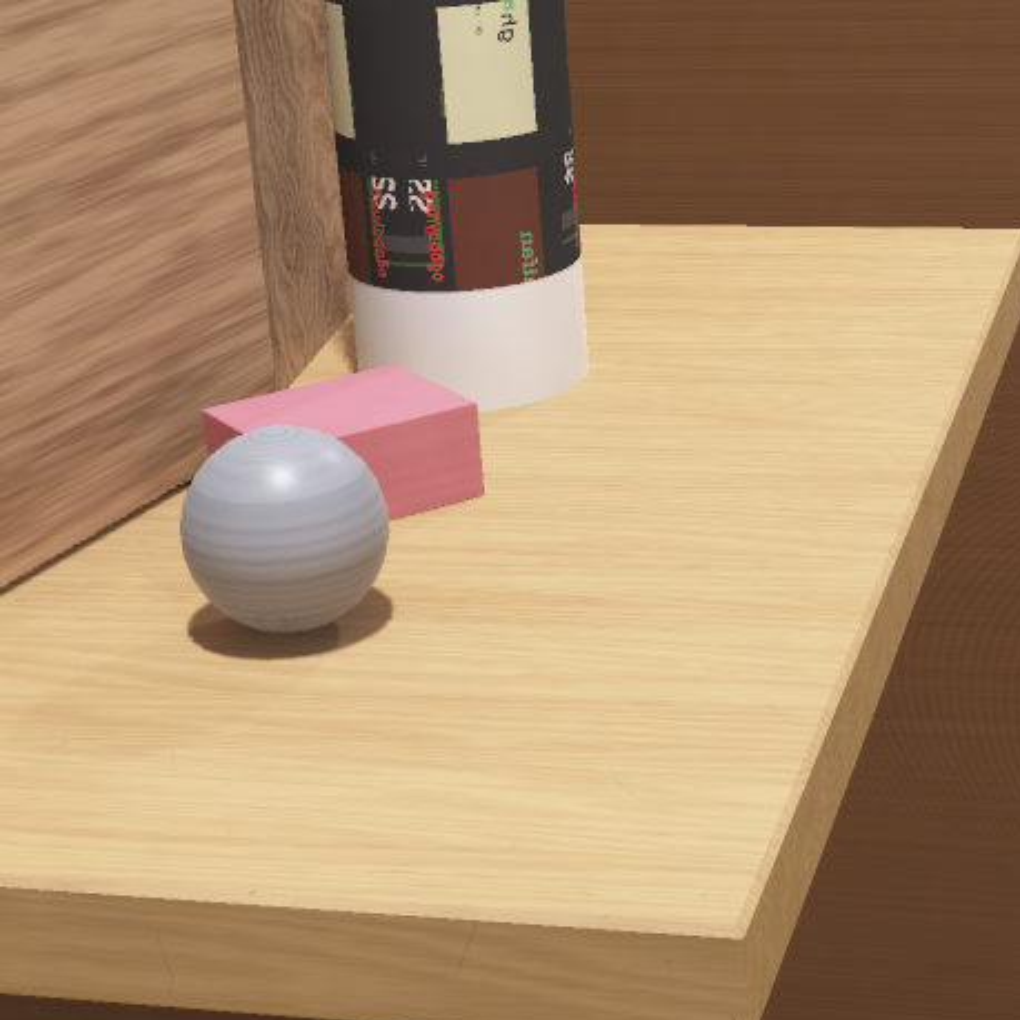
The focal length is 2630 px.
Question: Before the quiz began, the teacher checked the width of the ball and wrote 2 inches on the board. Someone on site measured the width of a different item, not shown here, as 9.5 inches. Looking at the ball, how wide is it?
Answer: 2 inches

